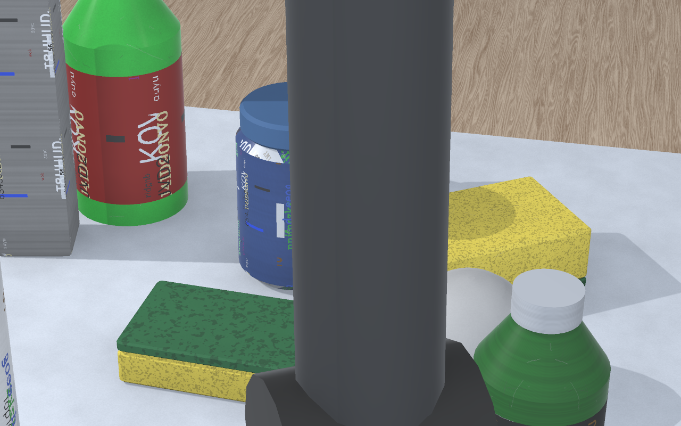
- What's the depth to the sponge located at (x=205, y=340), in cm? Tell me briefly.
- 74.9 cm.
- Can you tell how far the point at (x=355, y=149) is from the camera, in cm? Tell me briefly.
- I'd say 39.6 cm.
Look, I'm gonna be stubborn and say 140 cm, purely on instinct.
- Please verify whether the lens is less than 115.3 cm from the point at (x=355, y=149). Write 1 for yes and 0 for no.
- 1
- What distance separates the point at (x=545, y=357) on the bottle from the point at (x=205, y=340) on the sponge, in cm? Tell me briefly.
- I'd say 20.8 cm.
